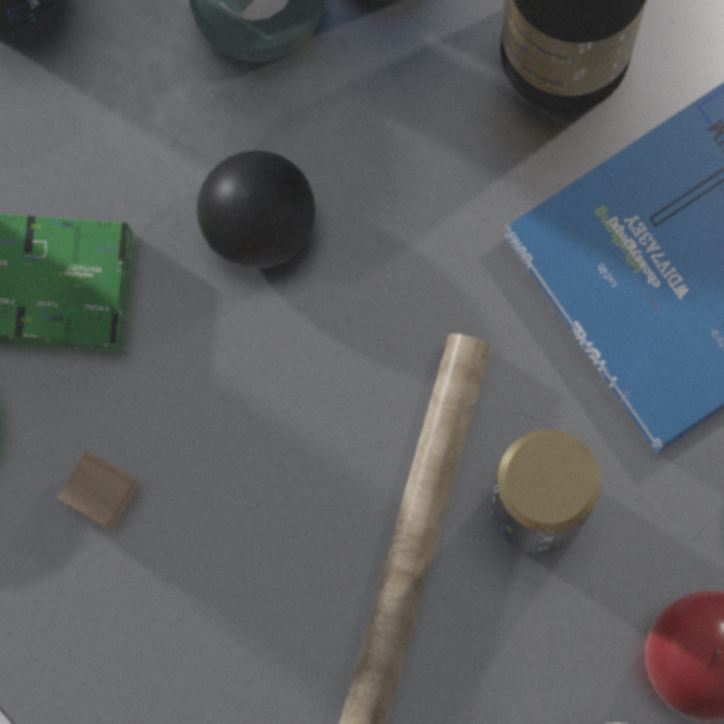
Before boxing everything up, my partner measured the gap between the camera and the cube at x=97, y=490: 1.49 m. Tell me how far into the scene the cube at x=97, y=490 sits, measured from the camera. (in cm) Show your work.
Depth ≈ 149.0 cm (from the question)
So the depth is 149.0 cm.
